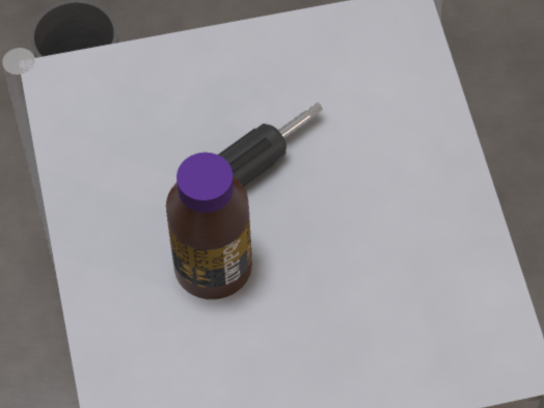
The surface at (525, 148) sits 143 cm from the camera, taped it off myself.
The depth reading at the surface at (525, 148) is 143 cm.
